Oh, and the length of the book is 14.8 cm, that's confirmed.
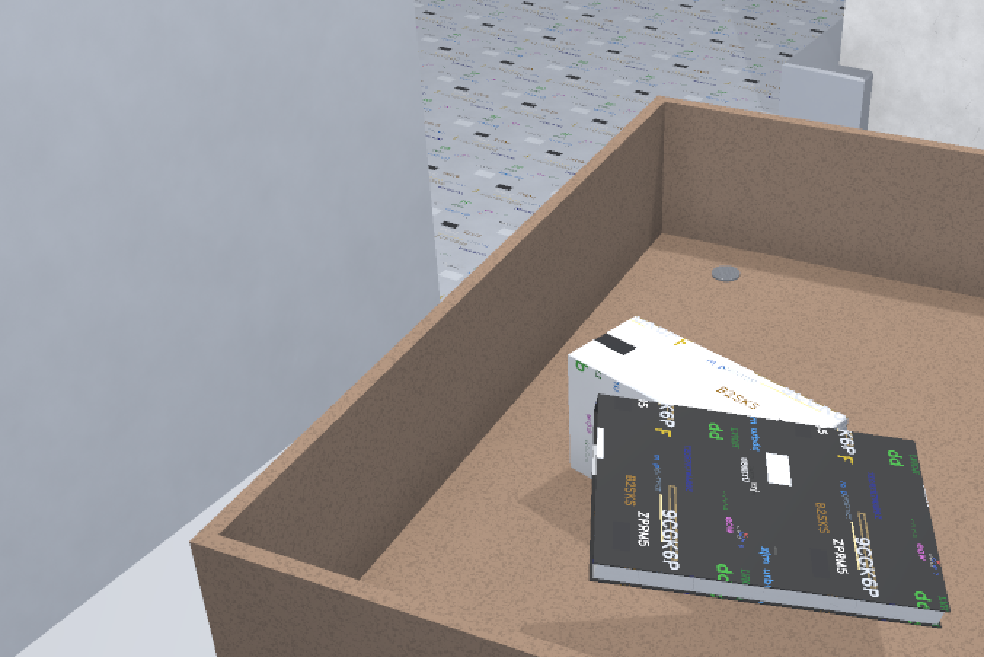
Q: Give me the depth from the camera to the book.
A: 58 cm from the camera.
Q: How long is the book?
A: 14.8 cm, going by the figure you gave.
